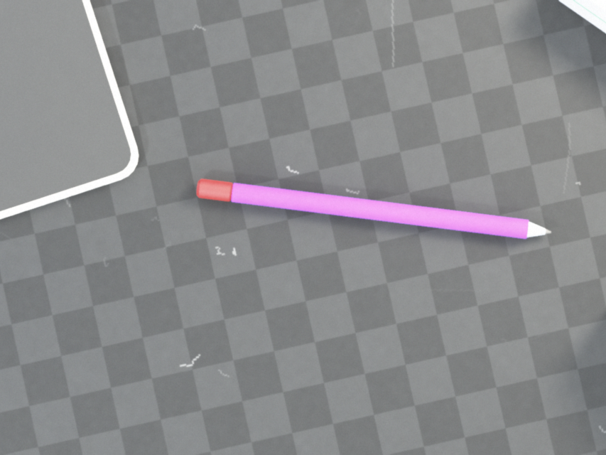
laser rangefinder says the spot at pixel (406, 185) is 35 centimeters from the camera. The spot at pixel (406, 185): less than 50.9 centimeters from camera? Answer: yep
